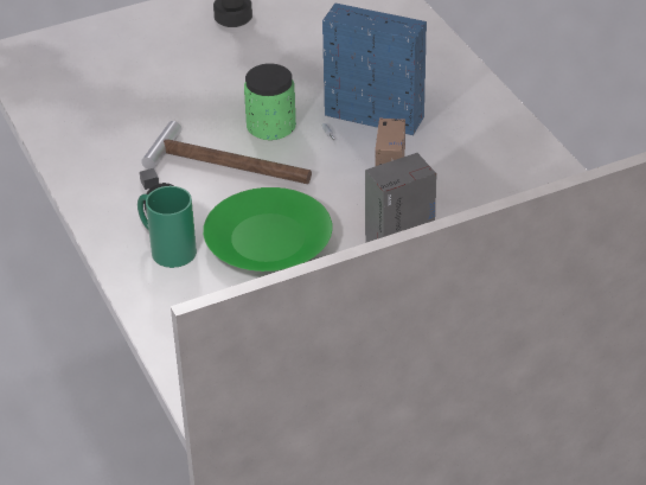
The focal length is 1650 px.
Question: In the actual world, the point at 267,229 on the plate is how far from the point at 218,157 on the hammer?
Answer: 0.19 meters

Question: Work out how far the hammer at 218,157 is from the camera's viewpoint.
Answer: 2.83 meters

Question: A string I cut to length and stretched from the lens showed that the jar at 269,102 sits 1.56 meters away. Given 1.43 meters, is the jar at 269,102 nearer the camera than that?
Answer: no

